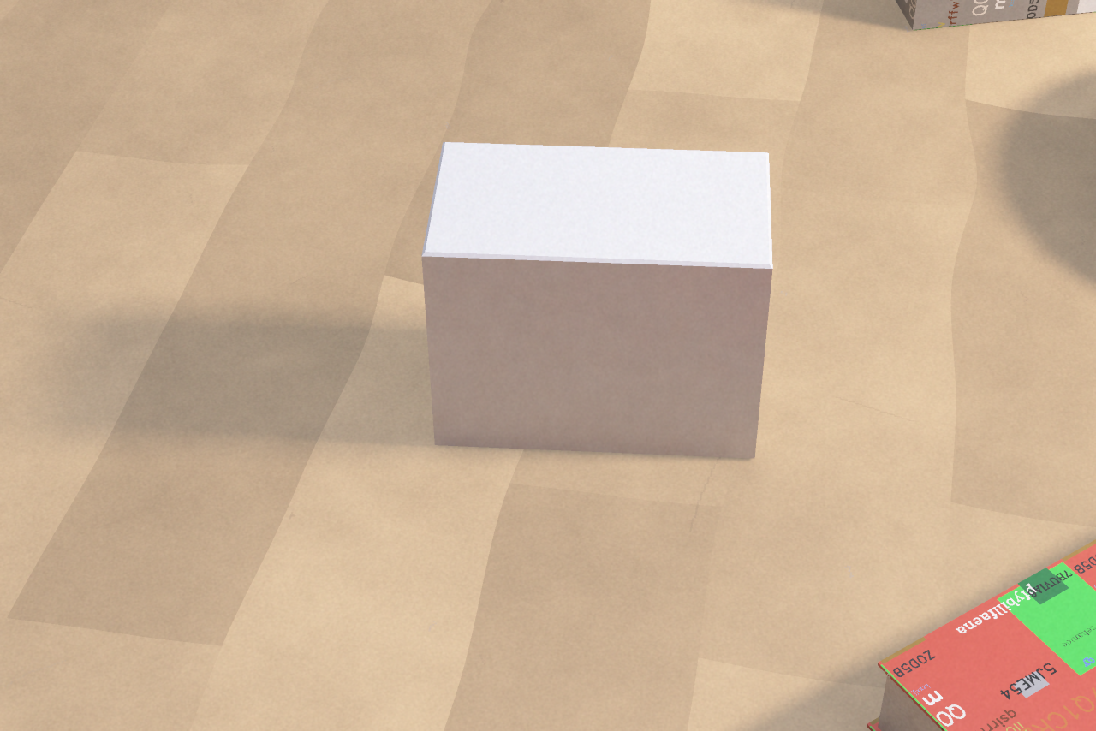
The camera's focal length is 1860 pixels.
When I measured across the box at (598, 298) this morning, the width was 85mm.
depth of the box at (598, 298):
460mm
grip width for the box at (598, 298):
85mm
